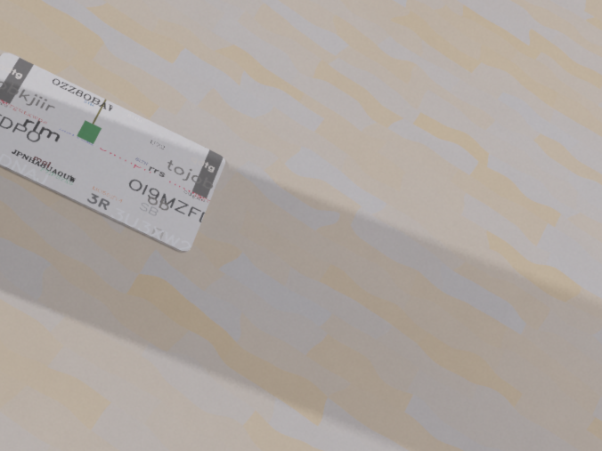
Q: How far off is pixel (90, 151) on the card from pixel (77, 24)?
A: 2.6 in
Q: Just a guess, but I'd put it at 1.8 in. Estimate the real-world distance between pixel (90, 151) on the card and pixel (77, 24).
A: 2.6 in
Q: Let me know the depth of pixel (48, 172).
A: 20.6 in
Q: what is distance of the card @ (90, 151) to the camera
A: 21.2 in
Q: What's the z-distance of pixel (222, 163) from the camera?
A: 22.1 in
